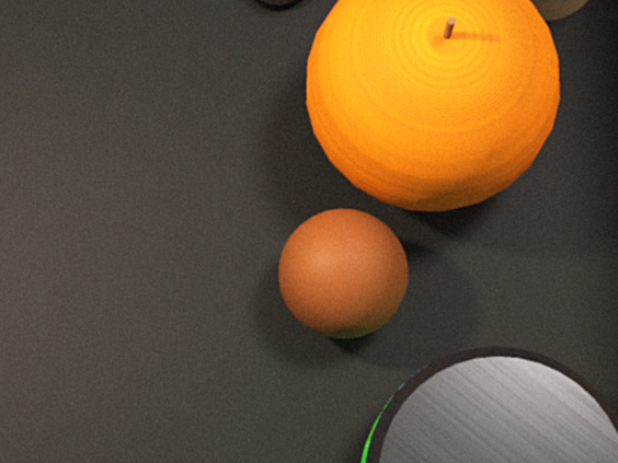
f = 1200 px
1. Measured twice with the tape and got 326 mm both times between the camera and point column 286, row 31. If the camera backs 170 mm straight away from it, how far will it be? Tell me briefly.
That comes to 496 mm.
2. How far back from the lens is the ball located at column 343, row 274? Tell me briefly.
275 mm from the camera.
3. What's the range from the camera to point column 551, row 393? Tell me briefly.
The depth is 274 mm.
